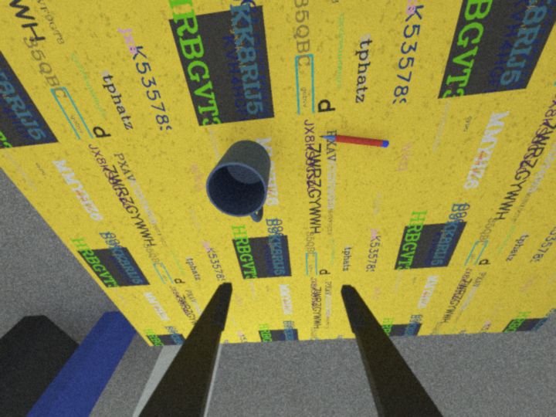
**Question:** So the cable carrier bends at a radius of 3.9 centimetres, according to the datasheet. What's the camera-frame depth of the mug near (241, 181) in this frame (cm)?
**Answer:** I'd estimate 38 cm.

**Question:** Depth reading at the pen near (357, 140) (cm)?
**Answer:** Roughly 33.2 cm.

